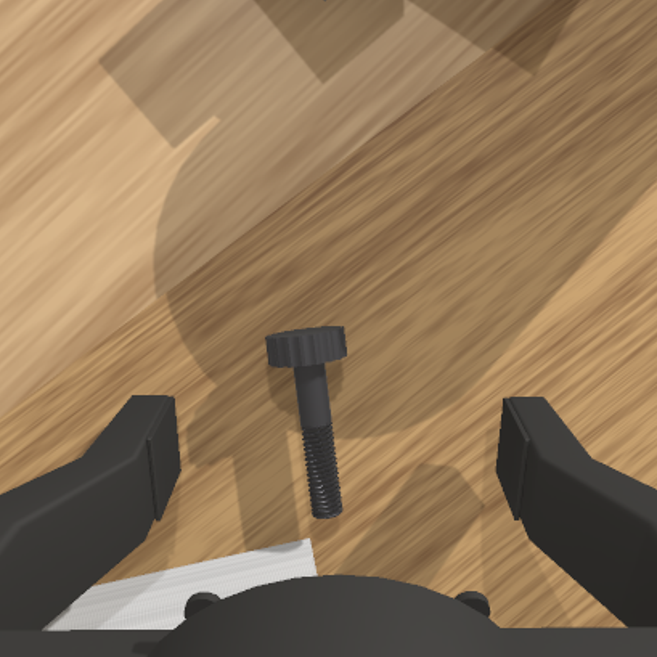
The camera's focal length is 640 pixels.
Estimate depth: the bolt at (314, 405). around 15.2 cm
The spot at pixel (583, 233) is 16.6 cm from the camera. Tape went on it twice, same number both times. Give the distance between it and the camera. 16.6 cm
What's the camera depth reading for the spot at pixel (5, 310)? around 16.1 cm
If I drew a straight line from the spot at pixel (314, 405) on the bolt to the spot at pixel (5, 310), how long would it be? around 8 cm
